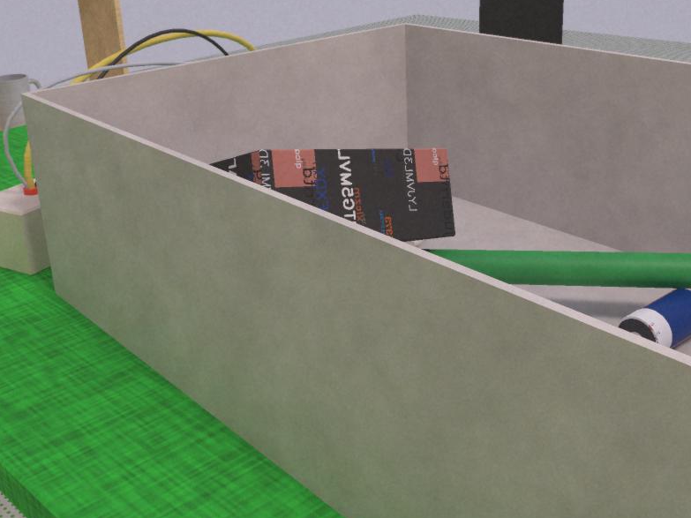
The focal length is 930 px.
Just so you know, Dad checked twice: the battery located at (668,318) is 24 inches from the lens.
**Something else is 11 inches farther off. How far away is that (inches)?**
35 inches

